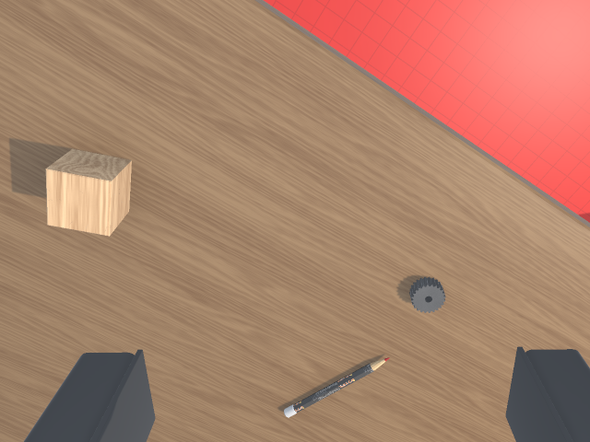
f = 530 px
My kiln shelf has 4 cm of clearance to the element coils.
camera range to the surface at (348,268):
41 cm.
